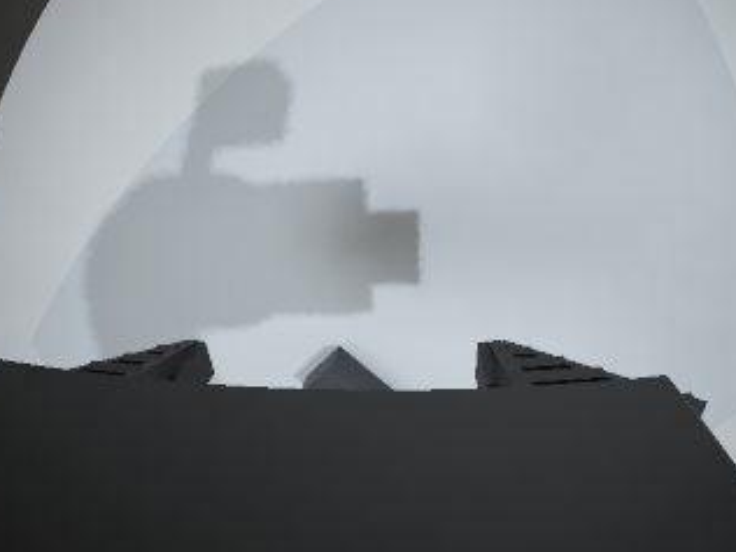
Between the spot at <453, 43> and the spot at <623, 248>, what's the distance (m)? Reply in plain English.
Roughly 0.126 m in a straight line.

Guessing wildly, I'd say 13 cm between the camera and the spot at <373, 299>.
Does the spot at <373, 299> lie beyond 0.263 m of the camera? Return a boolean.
false

